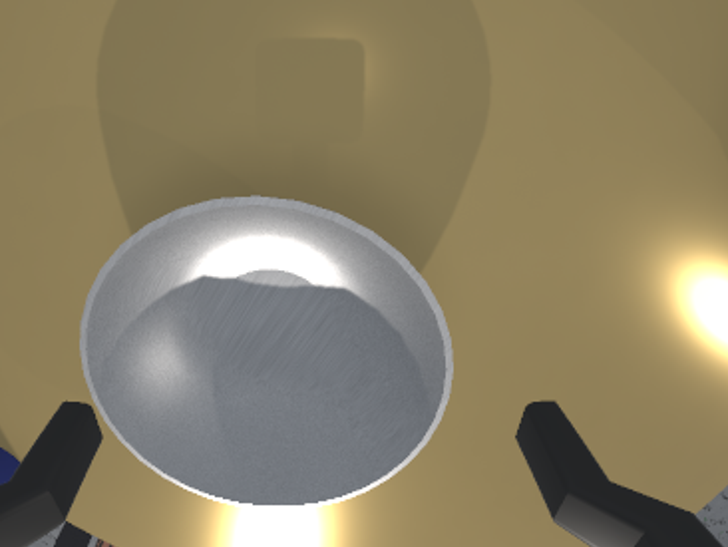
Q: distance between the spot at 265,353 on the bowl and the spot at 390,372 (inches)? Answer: About 2.5 inches.
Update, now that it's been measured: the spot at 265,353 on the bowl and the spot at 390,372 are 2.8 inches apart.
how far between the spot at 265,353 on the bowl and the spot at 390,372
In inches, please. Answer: I get 2.8 inches.
